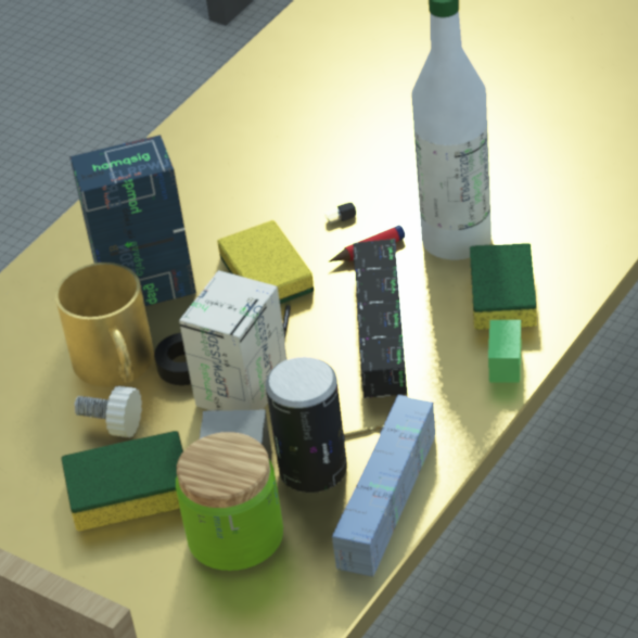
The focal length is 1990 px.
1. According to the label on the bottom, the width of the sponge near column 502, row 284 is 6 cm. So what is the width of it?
6 cm
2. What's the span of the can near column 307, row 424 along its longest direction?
13 cm
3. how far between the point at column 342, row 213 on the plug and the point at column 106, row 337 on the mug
32 cm
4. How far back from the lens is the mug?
187 cm
